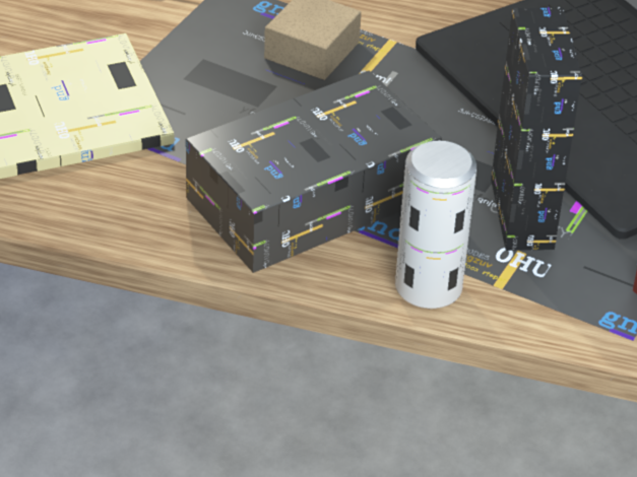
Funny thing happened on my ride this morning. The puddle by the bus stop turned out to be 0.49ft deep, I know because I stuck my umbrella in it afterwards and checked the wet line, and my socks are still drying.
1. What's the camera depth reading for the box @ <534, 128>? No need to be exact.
5ft.
